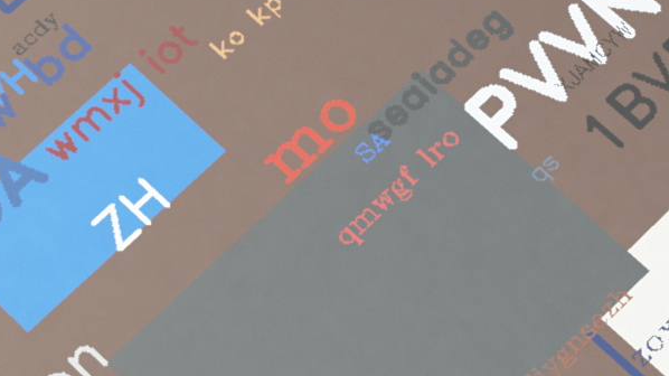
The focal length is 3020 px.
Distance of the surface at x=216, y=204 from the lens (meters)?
0.423

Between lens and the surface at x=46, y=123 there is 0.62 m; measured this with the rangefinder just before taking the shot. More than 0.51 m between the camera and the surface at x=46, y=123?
Yes

